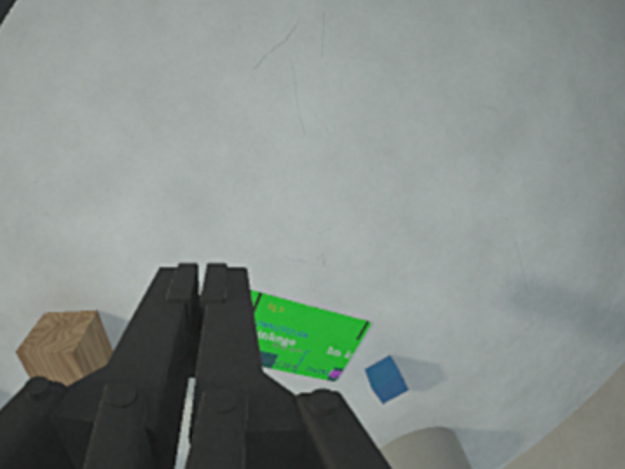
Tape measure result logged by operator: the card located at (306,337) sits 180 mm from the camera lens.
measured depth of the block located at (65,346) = 129 mm
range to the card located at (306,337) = 180 mm
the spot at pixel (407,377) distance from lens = 206 mm
